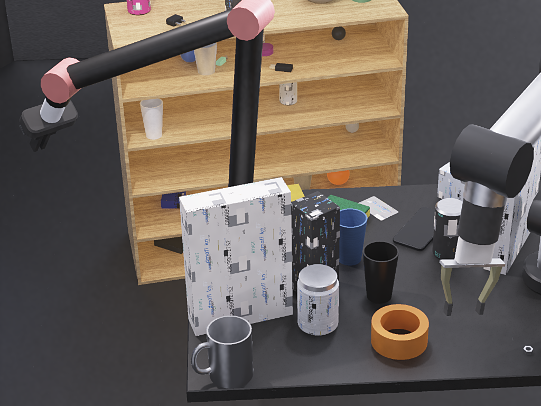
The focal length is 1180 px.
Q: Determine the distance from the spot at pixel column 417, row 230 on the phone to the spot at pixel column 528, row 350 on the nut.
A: 1.4 ft
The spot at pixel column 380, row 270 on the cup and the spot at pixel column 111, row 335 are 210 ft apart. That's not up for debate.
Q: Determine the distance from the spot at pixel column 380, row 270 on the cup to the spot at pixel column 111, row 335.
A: About 4.2 ft, going by the photo. Is 210 ft a typo?
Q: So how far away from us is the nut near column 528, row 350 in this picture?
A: 7.5 ft
